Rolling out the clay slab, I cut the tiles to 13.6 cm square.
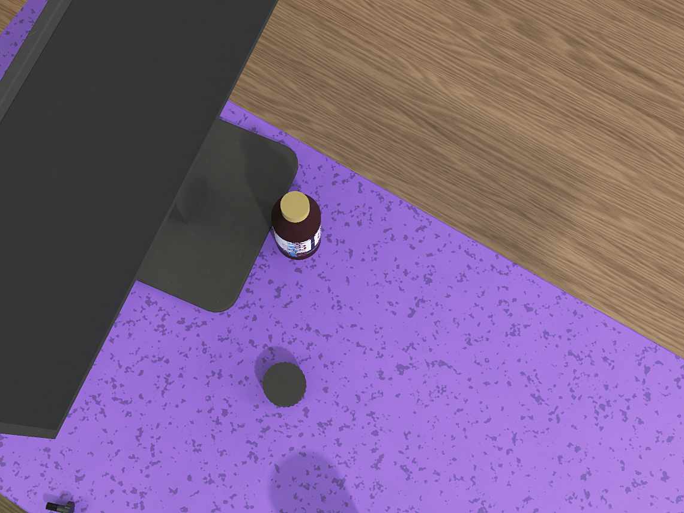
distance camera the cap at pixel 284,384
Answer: Approx. 85 cm.
